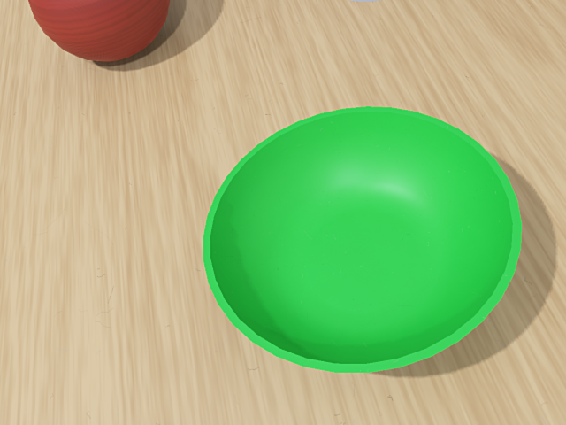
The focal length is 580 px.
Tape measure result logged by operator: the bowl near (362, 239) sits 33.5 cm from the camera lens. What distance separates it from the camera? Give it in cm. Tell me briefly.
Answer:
Depth: 33.5 cm.
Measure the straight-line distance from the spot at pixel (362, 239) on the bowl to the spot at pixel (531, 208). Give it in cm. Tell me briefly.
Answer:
I get 9.8 cm.
